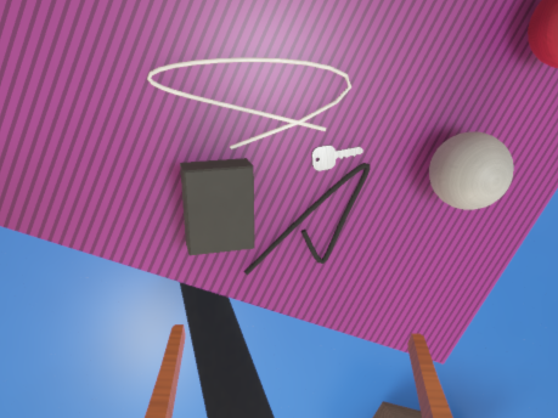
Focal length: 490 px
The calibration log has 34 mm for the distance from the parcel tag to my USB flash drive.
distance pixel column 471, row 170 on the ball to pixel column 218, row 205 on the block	204 mm
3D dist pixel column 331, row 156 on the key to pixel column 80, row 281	843 mm
